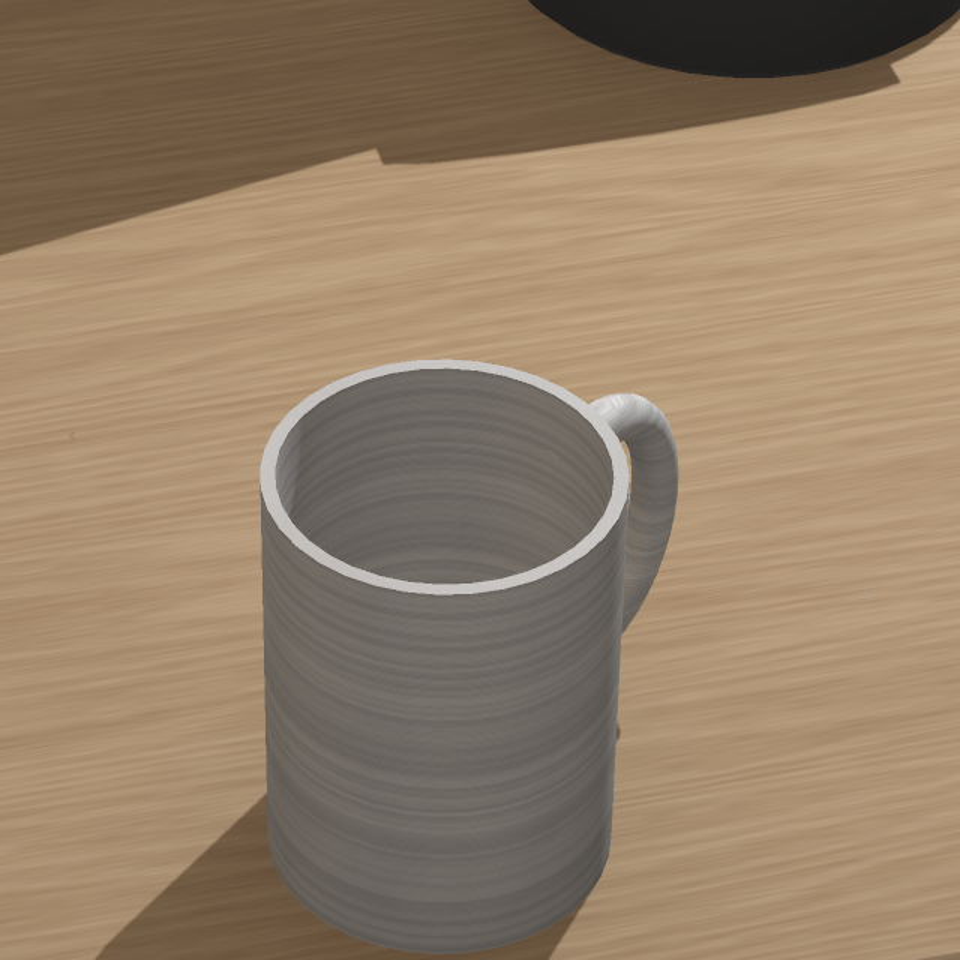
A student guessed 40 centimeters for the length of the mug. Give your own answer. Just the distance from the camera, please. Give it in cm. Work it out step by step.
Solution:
Real size: about 12.1 cm
Edge pixels: (379, 944), (491, 365)
Size in pixels = sqrt((491 - 379)^2 + (944 - 365)^2) = 590 px
Focal length: about 4290 px
Depth = focal length * real size / size in pixels = 4290 * 12.1 / 590 = 88.0 cm
